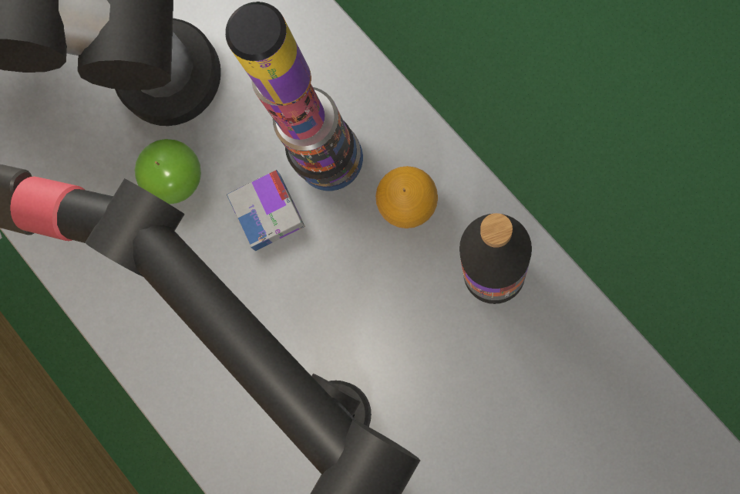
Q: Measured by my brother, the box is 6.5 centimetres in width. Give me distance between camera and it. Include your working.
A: Real span = 6.5 cm (as stated)
Opposite edges: (239, 222), (290, 198)
Span in the image = √((290 - 239)² + (222 - 198)²) = 56 px
Focal length ≈ 1020 px
Depth = focal length · real span / span in the image = 1020 · 6.5 / 56 = 118.4 cm
